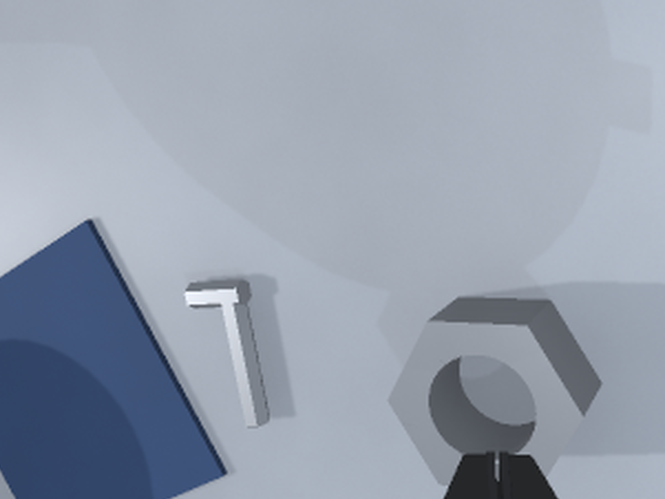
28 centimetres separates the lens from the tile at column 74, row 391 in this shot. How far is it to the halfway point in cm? 14 centimetres
